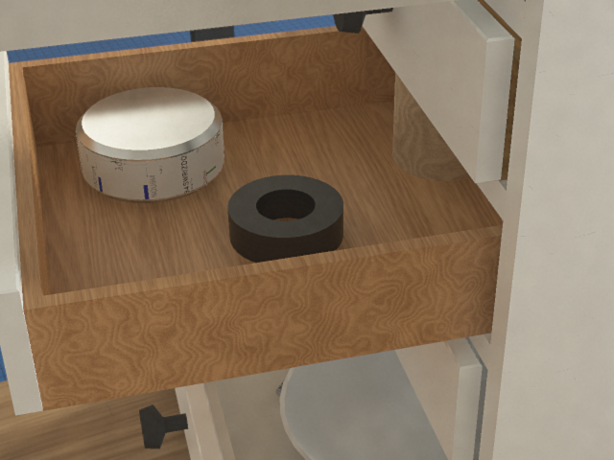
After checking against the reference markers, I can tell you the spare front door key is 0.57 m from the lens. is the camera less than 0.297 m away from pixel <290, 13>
Nope.
